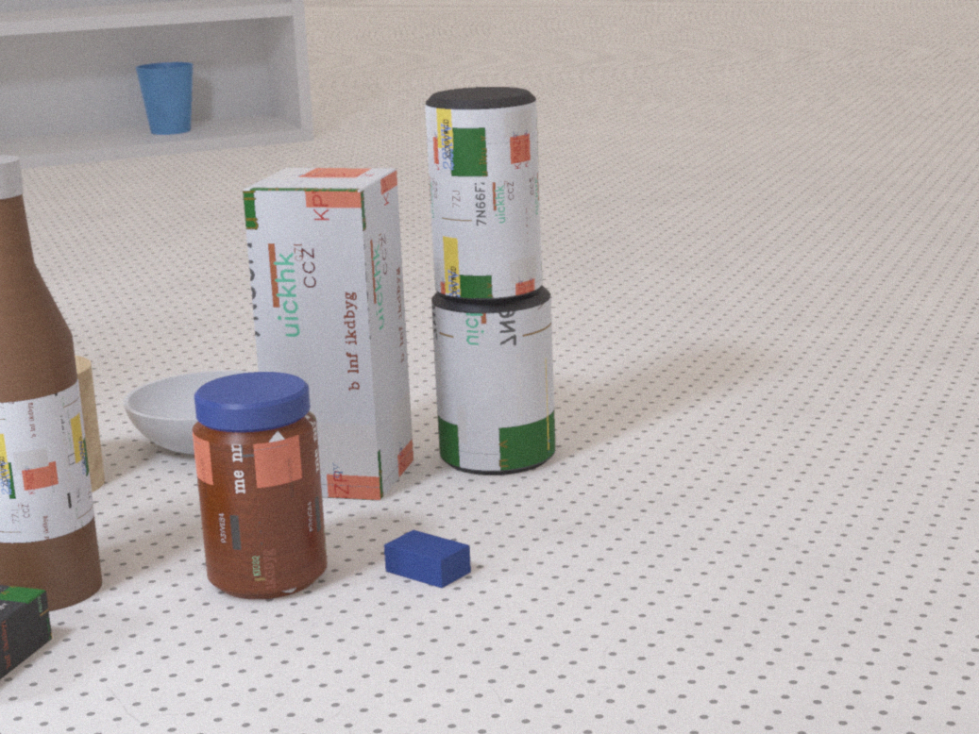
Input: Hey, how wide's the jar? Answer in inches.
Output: 2.5
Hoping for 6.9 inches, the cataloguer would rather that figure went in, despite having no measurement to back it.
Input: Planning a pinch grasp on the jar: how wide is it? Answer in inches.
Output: 2.5
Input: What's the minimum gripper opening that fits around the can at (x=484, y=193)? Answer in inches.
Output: 2.5
